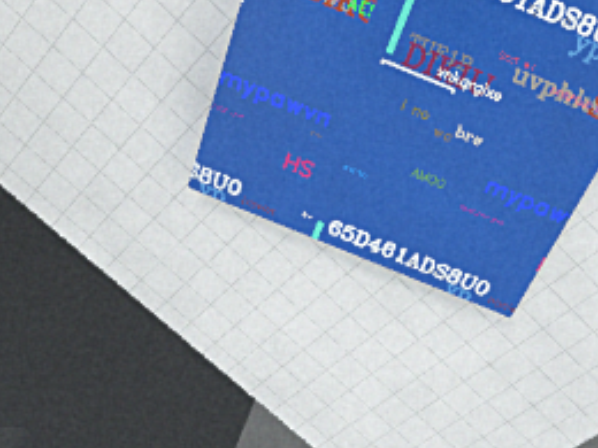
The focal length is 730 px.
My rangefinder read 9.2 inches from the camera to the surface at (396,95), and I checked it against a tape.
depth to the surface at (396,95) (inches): 9.2
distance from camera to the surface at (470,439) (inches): 12
